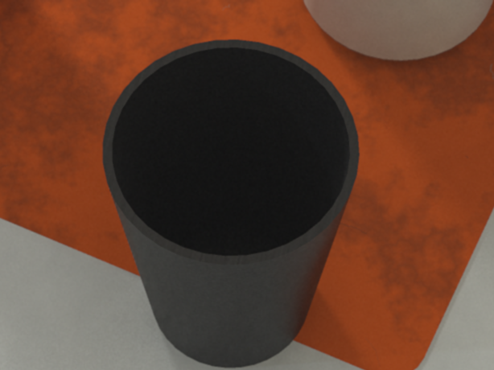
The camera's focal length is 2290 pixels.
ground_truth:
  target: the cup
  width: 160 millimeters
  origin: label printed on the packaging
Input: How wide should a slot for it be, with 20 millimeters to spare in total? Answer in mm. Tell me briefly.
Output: That would be 180 millimeters.
